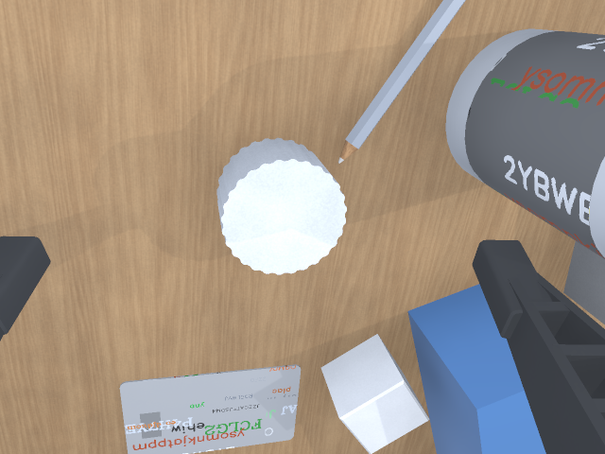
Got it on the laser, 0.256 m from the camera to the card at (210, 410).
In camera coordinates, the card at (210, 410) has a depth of 0.256 m.
